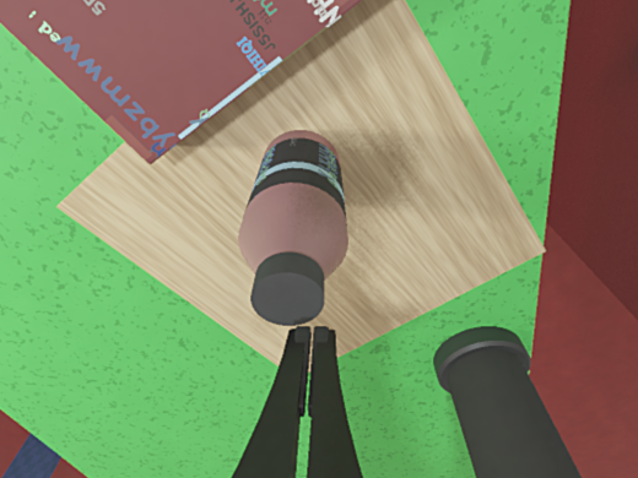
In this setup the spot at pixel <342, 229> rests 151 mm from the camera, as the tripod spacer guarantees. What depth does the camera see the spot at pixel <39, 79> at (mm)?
192
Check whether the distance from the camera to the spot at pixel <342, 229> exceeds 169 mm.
No.
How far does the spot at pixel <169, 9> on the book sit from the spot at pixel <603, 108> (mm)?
677
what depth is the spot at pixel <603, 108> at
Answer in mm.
571
